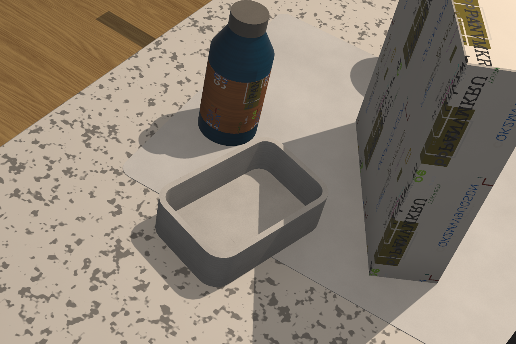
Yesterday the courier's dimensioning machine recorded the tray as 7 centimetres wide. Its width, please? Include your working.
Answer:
Real size = 7.0 cm (your figure)
So the width is 7.0 cm.
